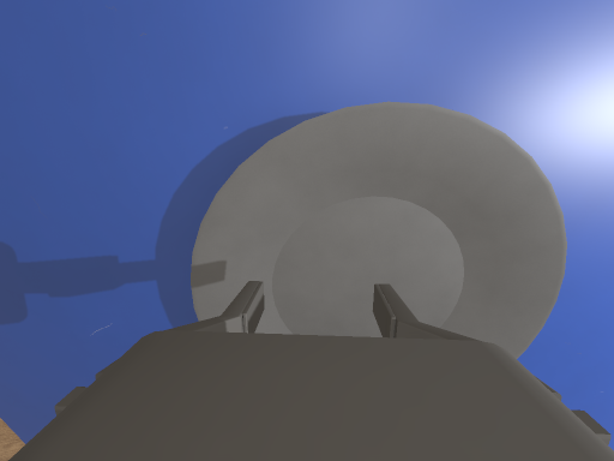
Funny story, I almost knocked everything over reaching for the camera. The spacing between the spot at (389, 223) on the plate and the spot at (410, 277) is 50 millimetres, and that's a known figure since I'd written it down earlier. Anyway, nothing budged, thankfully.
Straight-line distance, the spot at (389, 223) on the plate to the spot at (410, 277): 50 millimetres.
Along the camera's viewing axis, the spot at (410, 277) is 188 millimetres out.
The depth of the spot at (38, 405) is 253 millimetres.
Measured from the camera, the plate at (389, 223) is 172 millimetres away.
